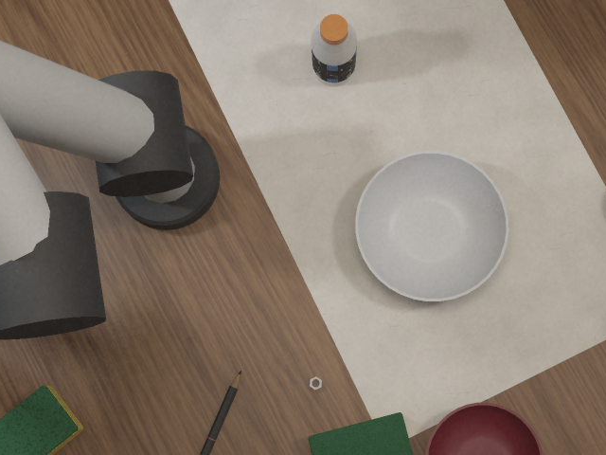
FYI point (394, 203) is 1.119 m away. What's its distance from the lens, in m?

1.119

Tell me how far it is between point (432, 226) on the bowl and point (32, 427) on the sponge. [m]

0.453

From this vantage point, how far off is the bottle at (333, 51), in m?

1.063

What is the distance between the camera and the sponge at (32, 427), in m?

1.064

